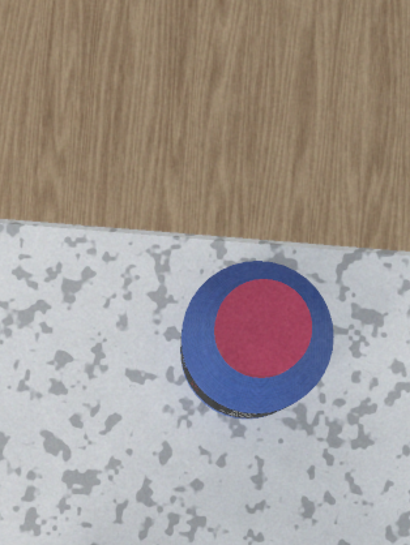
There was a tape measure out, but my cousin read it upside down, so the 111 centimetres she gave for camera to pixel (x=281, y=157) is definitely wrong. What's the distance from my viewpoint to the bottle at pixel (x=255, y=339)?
46 centimetres.

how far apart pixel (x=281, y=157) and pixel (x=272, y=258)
66 centimetres.

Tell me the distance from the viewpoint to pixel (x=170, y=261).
57.4 centimetres.

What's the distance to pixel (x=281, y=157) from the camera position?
122.8 centimetres.

